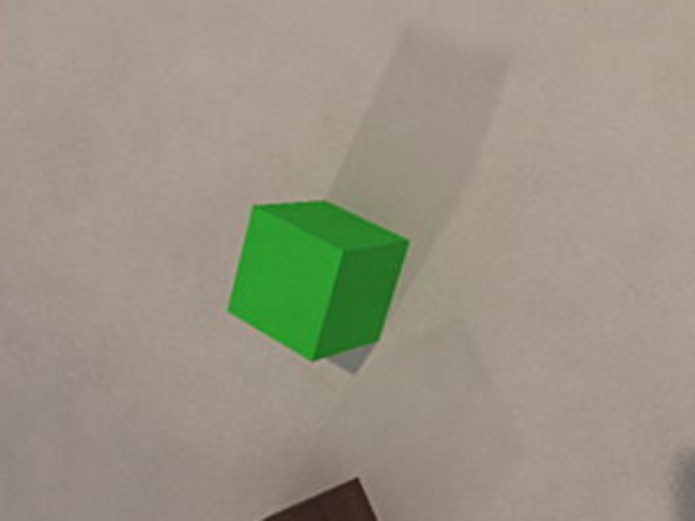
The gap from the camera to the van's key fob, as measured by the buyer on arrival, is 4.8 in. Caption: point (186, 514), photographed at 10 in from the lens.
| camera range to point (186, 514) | 10 in |
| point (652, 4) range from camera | 6.4 in |
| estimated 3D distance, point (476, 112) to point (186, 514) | 5.8 in |
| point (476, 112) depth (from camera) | 7.3 in |
